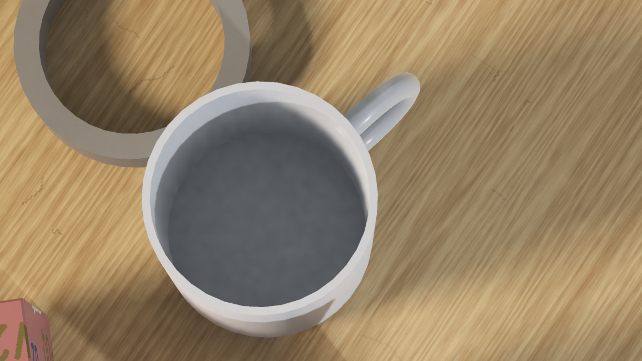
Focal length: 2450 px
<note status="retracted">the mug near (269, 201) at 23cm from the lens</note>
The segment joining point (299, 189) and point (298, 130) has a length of 3cm.
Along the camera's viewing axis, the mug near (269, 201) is 101.1cm out.
